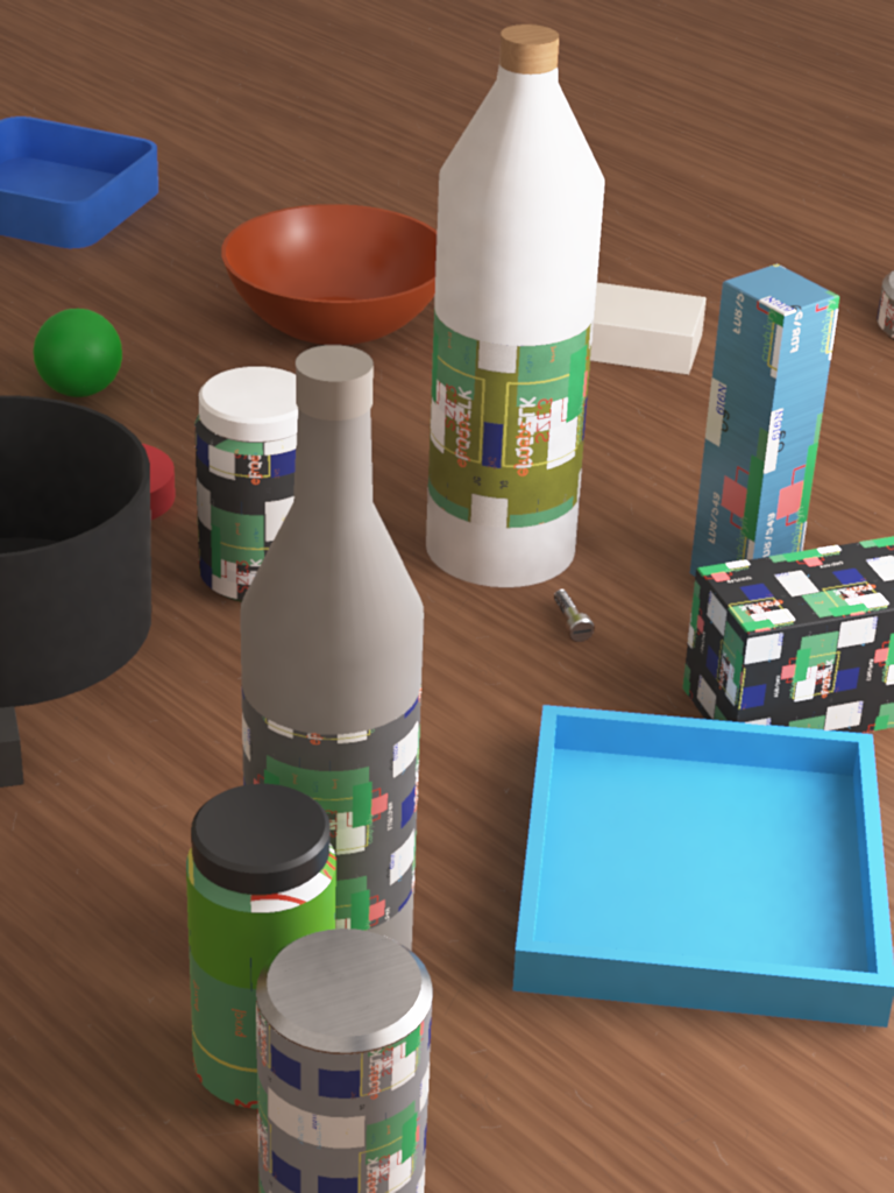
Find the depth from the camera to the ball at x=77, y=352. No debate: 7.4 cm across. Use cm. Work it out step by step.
Physical size = 7.4 cm (from the question)
Edge pixels: (34, 353), (121, 353)
Size in the image = 121 - 34 = 87 px
Focal length ~ 2250 px
Depth = focal length * physical size / size in the image = 2250 * 7.4 / 87 = 191.4 cm
